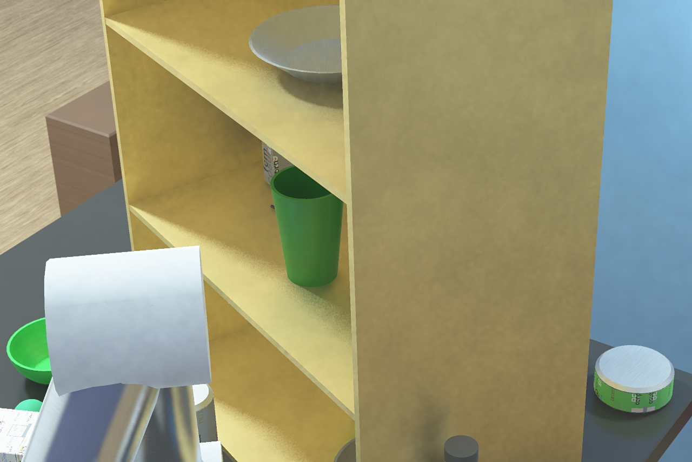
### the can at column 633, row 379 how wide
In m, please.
0.08 m

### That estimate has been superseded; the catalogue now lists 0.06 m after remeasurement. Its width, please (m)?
0.06 m

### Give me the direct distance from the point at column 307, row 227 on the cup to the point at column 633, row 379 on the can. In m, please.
0.31 m

